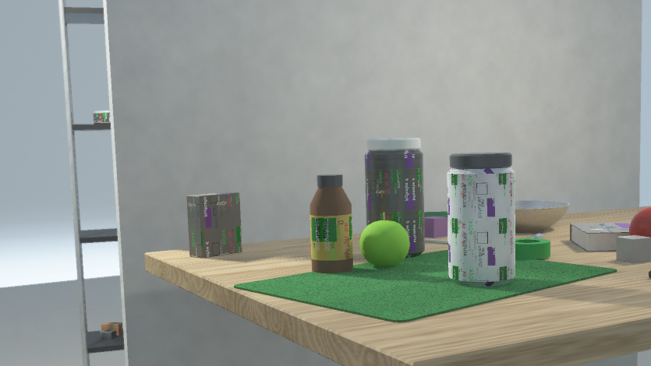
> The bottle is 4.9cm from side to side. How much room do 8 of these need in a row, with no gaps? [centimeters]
39.2cm
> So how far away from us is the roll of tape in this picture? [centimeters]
approx. 103cm
